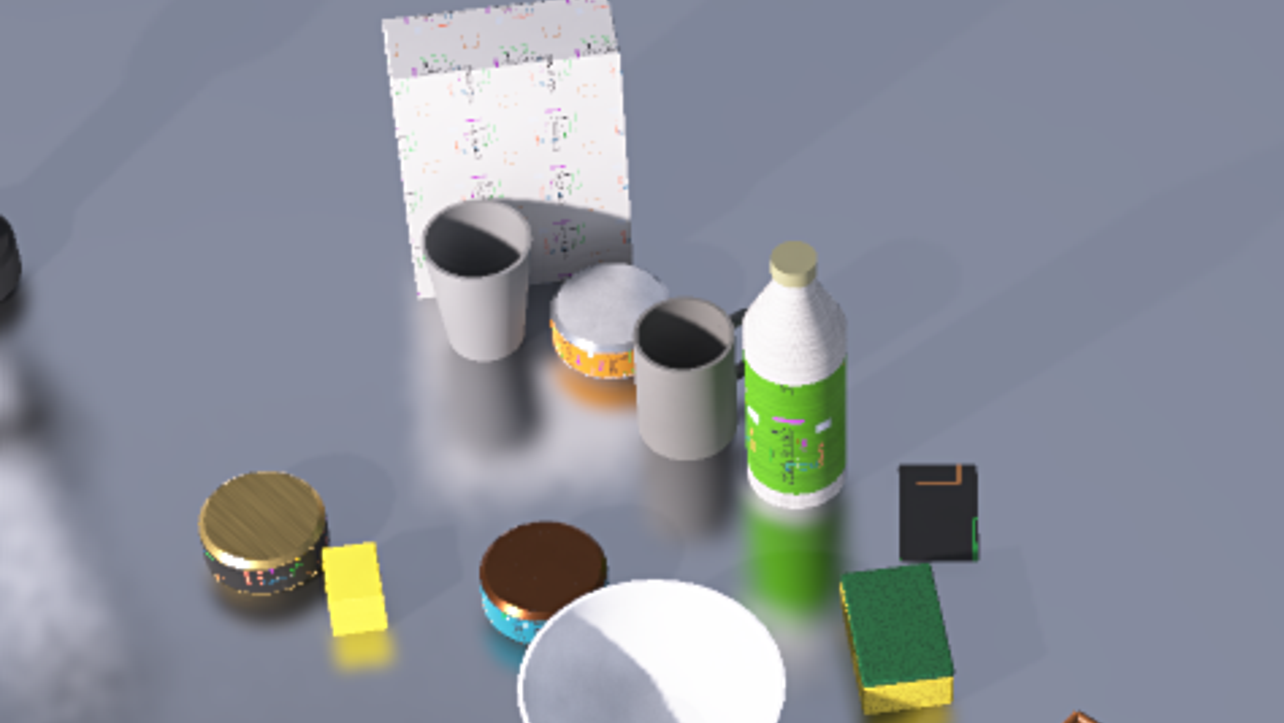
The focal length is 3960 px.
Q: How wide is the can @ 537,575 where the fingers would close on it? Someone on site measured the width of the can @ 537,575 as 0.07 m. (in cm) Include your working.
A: Physical size = 7.0 cm, as given
So the width is 7.0 cm.
